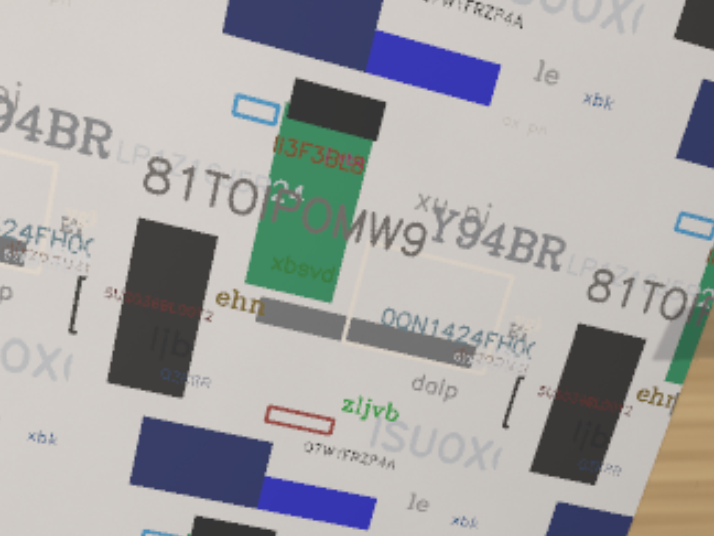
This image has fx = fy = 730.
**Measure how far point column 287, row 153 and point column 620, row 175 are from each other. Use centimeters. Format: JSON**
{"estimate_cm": 7.5}

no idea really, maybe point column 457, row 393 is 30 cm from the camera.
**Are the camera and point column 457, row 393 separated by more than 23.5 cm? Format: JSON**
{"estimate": false}

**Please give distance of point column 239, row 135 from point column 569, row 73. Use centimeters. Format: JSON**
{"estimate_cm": 7.3}

